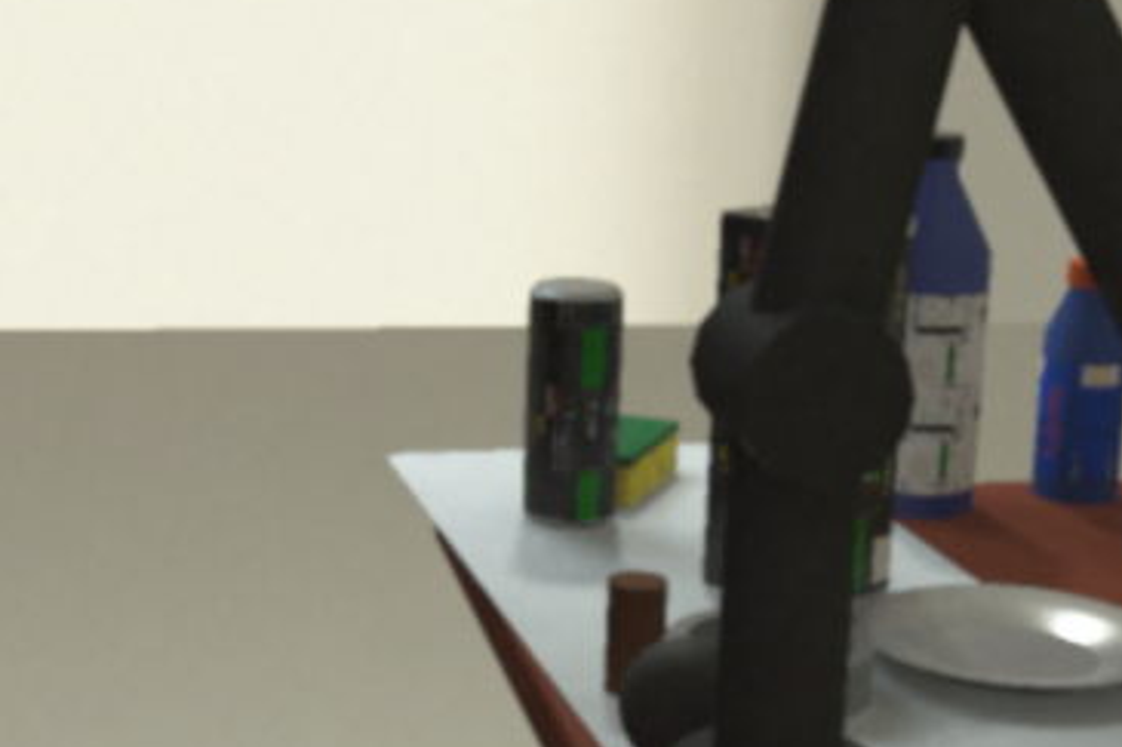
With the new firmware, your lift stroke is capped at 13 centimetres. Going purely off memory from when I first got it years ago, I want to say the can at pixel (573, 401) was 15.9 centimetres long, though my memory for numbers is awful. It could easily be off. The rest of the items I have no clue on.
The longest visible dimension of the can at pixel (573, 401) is 13.9 centimetres.
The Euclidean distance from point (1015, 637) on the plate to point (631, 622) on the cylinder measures 21.3 centimetres.
